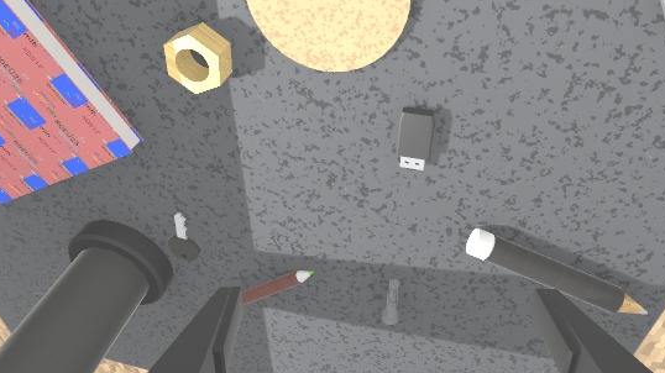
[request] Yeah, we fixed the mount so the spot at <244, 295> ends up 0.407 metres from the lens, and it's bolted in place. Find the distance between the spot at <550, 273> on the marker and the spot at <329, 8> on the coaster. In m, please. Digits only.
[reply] 0.193
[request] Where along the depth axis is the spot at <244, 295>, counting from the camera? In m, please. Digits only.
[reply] 0.407
